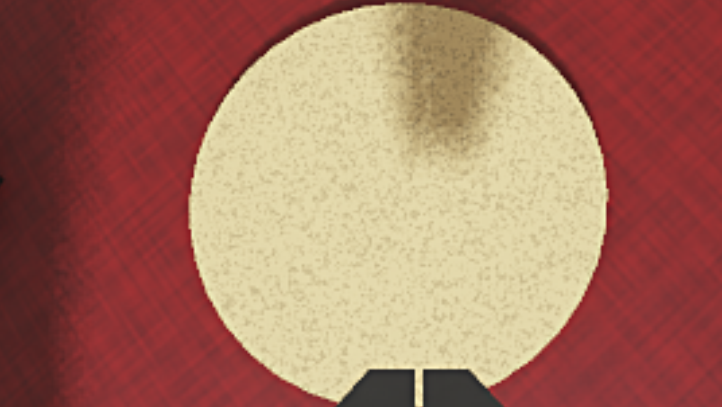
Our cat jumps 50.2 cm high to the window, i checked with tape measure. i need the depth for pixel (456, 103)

About 15.8 cm

